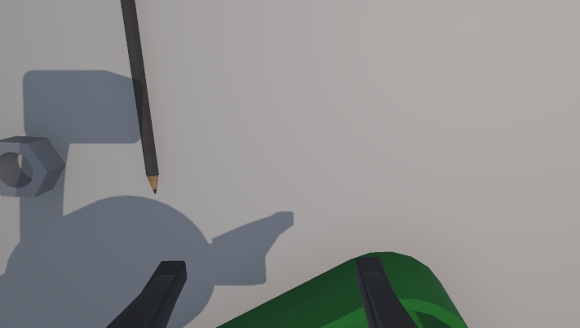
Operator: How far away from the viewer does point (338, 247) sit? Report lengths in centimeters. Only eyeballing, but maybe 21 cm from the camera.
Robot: 24.1 centimetres
